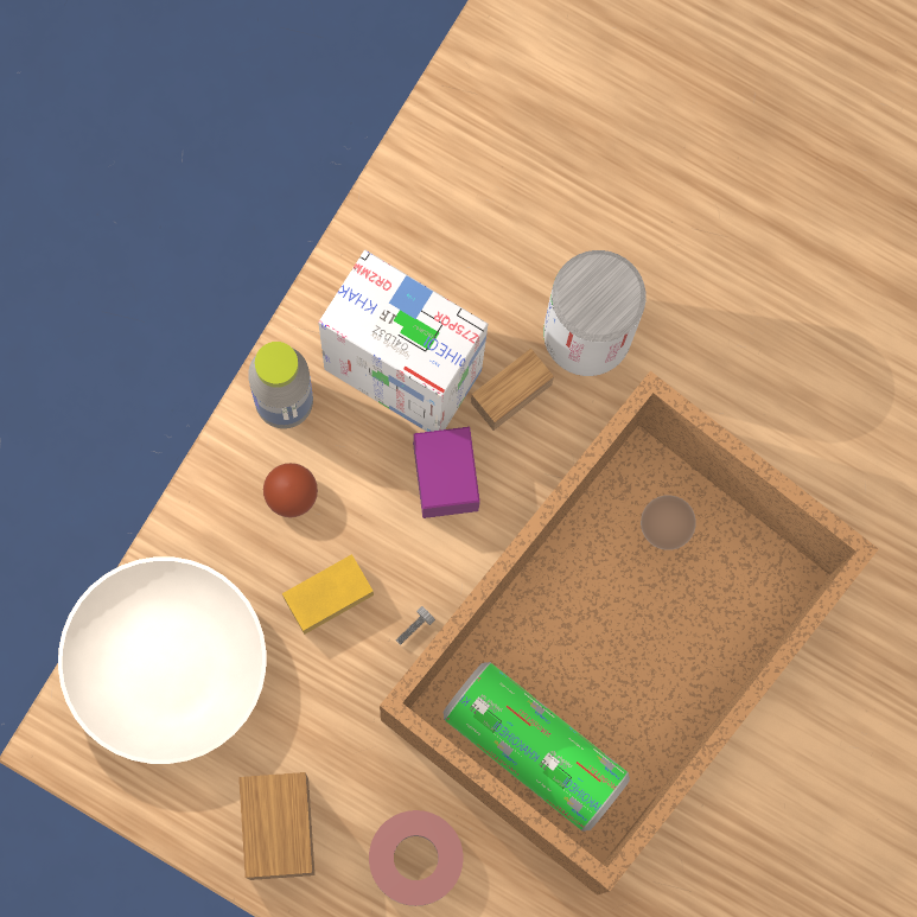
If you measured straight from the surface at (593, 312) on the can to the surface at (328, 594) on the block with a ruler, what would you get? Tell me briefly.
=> Around 0.28 m.
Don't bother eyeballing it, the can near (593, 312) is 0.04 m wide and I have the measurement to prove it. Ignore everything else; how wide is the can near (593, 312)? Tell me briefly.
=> It's 0.04 m, as stated.
